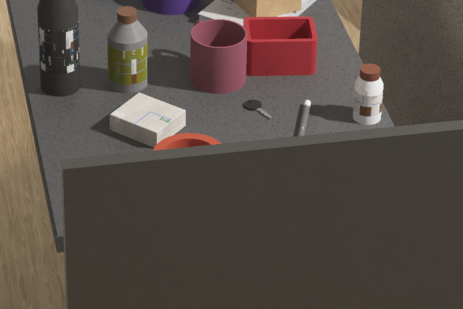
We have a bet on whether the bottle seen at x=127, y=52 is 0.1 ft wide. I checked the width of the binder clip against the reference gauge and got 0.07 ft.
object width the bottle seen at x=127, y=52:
0.2 ft
